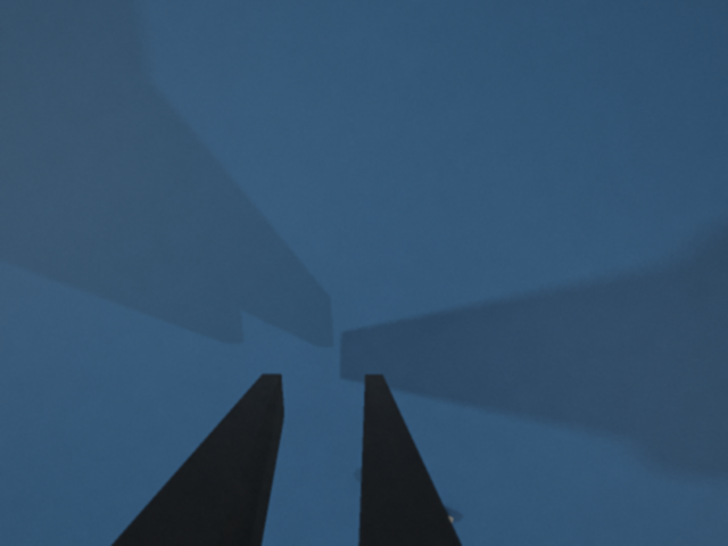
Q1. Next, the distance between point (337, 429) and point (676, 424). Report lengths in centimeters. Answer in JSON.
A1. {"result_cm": 7.8}

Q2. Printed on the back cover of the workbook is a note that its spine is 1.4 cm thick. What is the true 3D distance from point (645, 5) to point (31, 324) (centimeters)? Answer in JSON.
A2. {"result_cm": 14.2}

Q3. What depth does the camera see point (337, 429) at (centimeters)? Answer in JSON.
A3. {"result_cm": 13.6}

